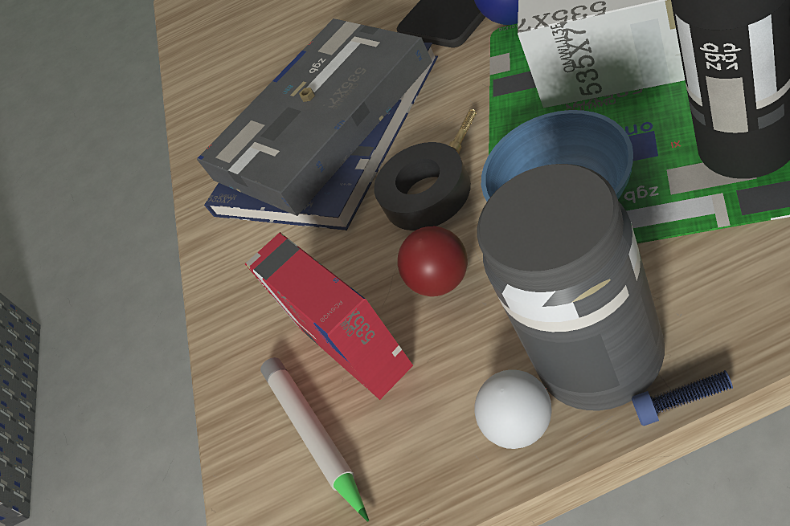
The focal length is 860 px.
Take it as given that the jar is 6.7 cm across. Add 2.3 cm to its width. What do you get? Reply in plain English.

Going by the figure you gave, it's 9 cm.

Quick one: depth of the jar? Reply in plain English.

The jar sits 37 cm from the camera.

